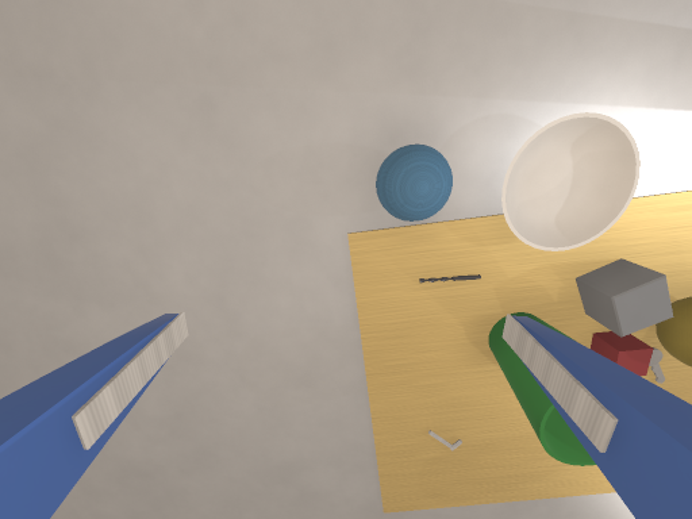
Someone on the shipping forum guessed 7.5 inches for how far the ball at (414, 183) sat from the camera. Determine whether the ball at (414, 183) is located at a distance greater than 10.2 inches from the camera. No
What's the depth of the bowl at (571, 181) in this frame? Approx. 9.8 inches
